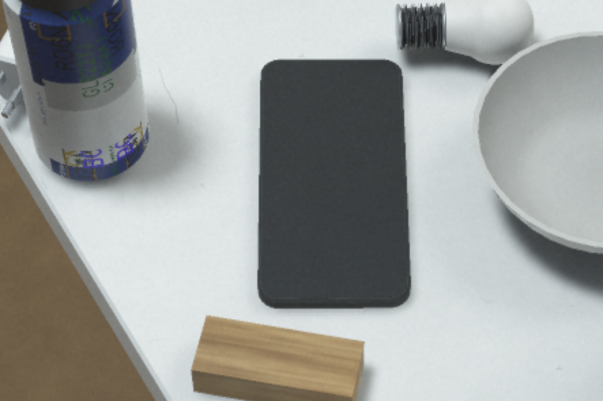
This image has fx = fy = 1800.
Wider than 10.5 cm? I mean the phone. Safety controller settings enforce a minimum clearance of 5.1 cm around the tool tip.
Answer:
no
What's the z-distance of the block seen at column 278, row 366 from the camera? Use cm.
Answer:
86
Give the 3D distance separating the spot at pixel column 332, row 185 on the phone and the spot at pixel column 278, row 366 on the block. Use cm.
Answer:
12.1
